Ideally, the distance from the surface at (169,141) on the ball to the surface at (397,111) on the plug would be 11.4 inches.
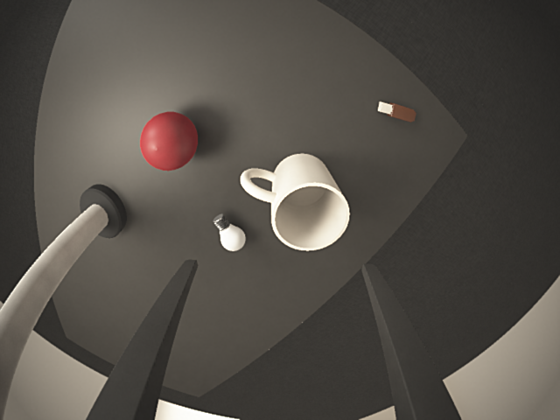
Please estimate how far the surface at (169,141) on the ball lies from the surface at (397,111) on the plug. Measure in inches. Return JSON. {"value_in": 10.1}
